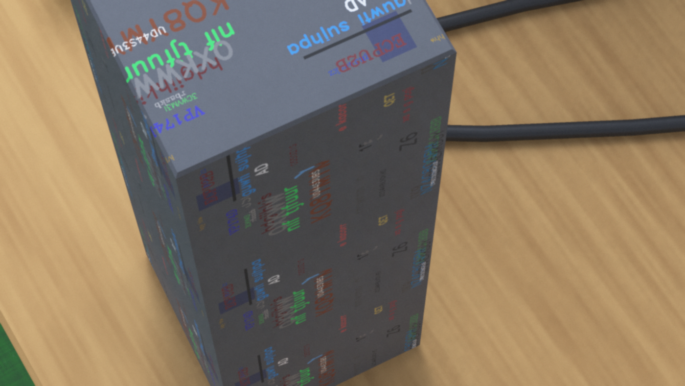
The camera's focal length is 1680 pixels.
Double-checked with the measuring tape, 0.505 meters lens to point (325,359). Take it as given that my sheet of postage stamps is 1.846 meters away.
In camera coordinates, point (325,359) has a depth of 0.505 meters.
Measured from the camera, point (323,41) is 0.359 meters away.
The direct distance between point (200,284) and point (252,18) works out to 0.075 meters.
